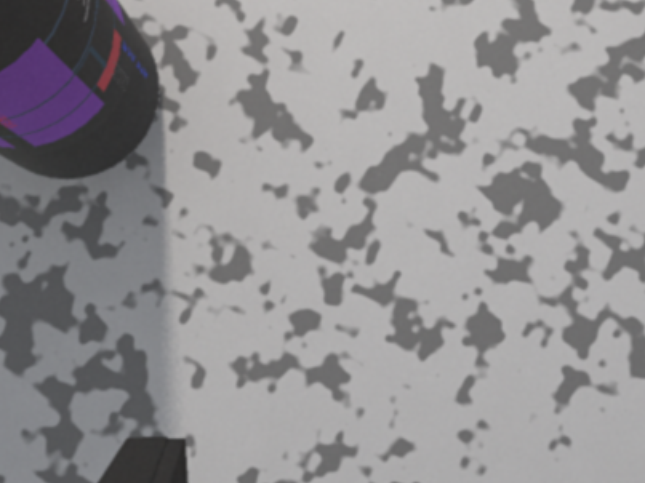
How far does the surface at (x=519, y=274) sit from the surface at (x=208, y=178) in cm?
9.5
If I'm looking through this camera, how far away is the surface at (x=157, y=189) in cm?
32.2
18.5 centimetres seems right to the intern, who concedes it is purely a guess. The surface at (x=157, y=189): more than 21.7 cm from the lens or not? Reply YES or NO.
YES.
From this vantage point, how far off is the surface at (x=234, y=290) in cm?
31.7
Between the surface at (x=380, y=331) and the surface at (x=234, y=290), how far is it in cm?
4.4
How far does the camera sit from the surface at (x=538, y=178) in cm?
31.8
